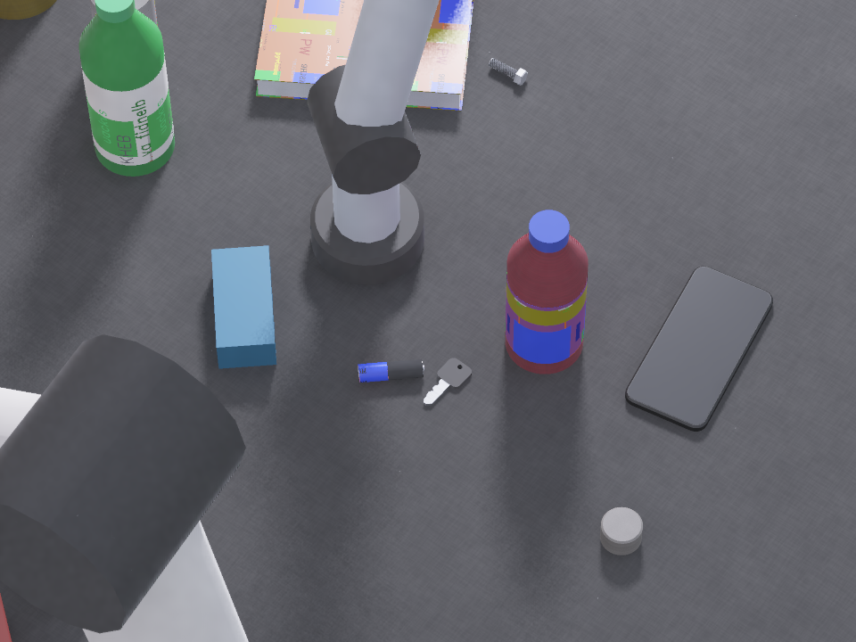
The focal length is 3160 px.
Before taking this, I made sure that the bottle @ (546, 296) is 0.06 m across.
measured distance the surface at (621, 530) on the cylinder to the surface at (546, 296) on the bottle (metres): 0.18
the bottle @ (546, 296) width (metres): 0.06
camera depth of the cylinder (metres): 2.36
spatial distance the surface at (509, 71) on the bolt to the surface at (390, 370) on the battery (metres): 0.31
